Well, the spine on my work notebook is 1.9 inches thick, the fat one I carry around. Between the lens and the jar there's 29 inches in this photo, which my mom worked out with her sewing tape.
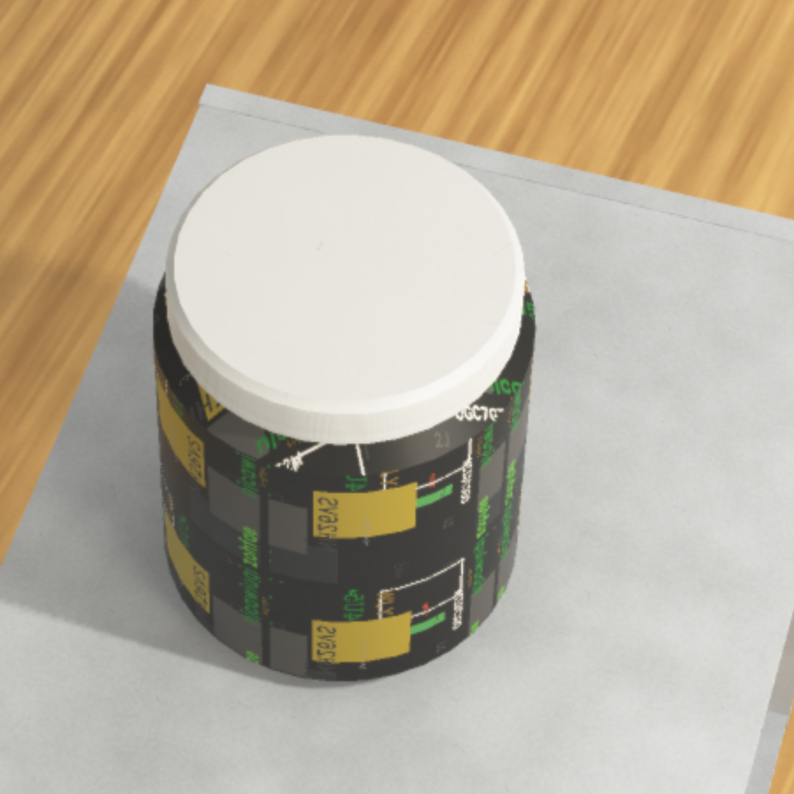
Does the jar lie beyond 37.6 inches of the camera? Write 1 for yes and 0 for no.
0

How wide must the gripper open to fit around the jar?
3.2 inches.

